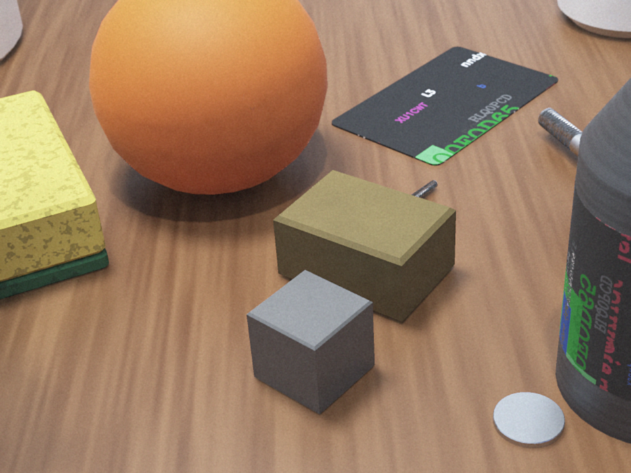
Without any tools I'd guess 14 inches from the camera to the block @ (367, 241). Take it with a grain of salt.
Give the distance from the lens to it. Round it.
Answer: That's 12 inches.
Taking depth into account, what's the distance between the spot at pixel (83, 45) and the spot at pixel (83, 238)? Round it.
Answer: My estimate is 7 inches.
